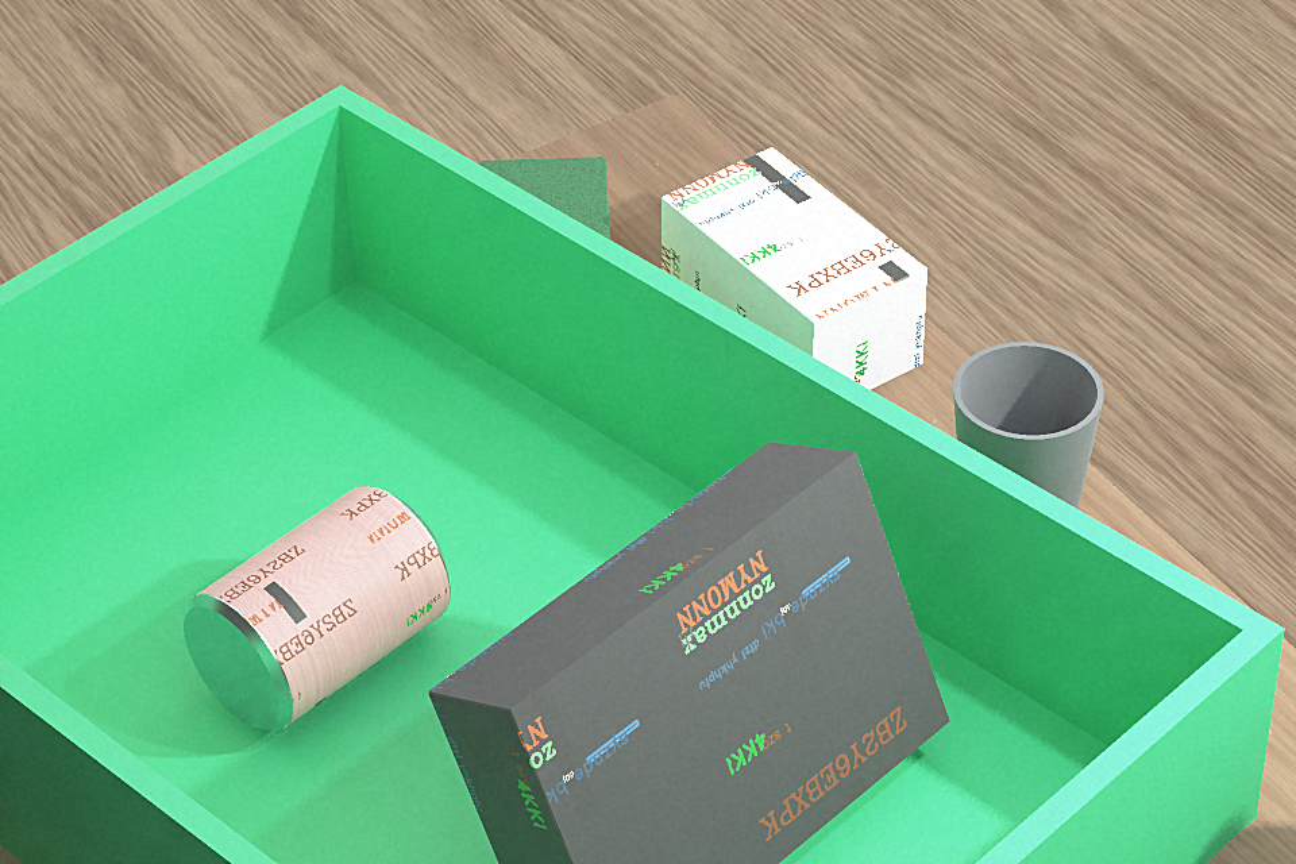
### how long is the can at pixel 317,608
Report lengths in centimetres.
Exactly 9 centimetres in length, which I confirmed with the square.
9 centimetres

